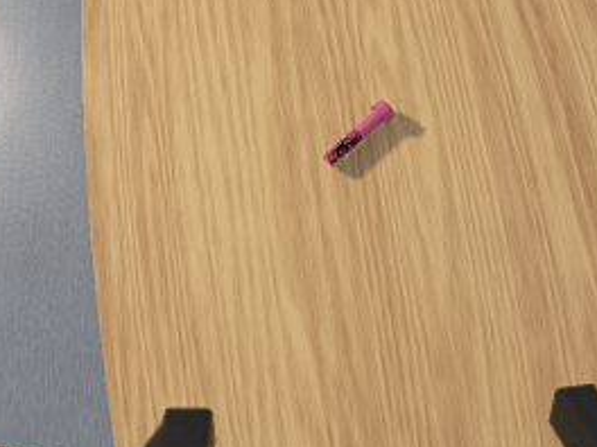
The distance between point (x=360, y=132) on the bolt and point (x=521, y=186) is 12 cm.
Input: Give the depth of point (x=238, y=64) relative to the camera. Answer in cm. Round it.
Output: 48 cm
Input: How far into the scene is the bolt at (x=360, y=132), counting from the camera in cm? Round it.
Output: 44 cm
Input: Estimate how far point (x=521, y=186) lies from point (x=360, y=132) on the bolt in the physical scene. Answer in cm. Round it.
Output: 12 cm
